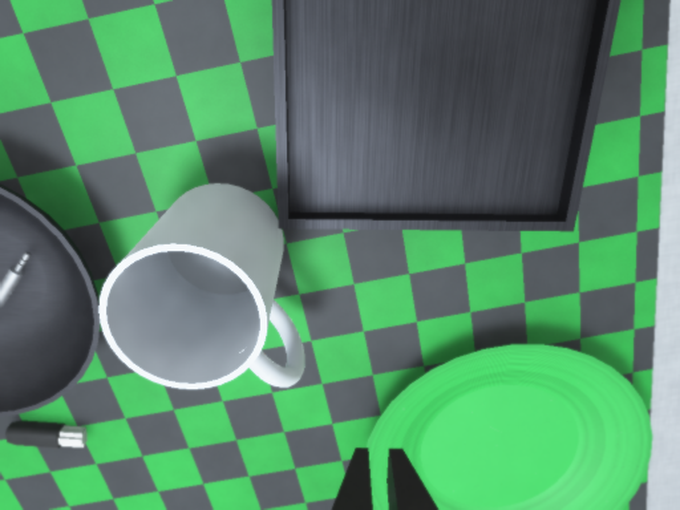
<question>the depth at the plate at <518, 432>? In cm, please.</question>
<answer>Measured from the camera, the plate at <518, 432> is 36.7 cm away.</answer>
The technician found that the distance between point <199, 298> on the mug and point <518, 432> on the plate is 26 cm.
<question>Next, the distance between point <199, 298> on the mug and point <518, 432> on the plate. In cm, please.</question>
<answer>The distance from point <199, 298> on the mug to point <518, 432> on the plate is 26 cm.</answer>
